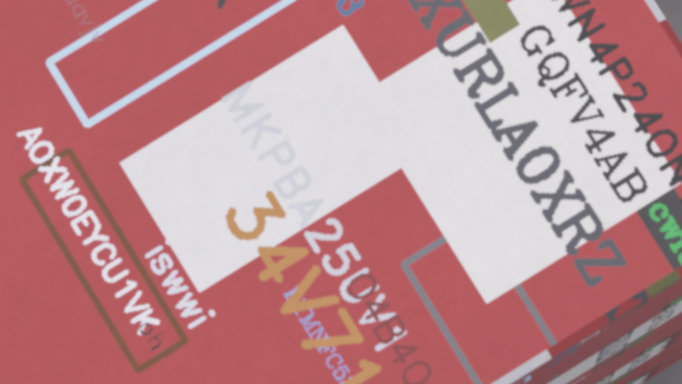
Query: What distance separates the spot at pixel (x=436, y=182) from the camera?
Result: Around 295 millimeters.
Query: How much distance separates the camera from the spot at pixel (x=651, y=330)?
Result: Around 350 millimeters.
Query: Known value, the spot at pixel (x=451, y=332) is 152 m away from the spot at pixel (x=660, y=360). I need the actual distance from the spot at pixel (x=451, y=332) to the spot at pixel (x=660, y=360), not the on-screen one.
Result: It looks closer to 152 millimeters, so I'd double-check that 152 m.
